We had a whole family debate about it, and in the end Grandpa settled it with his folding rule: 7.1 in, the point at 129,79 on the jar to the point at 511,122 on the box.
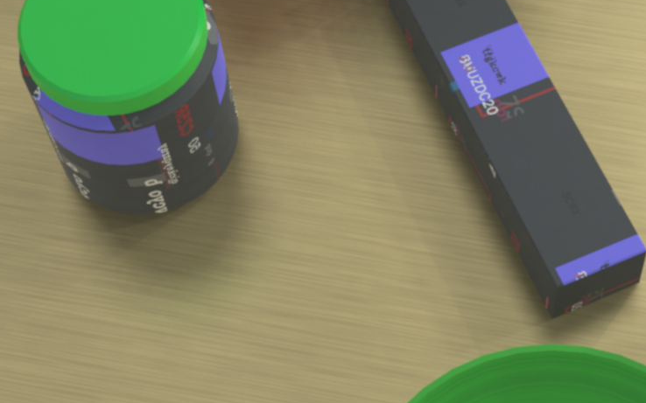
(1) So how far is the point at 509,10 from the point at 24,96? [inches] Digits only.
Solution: 9.7
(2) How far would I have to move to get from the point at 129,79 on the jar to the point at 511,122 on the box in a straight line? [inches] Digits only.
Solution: 7.1
